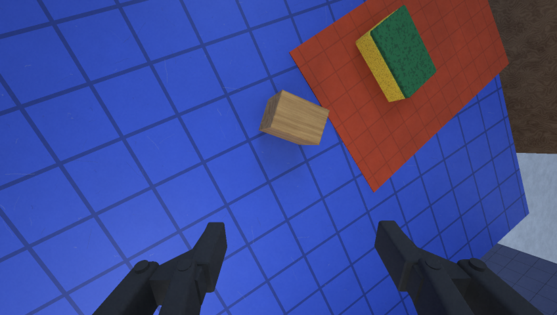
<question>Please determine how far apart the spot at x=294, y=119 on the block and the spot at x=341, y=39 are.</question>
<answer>14.5 centimeters</answer>
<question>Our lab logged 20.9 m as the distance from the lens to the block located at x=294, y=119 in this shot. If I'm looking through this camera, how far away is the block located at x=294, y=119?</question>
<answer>It looks closer to 20.9 centimeters, so I'd double-check that 20.9 m.</answer>
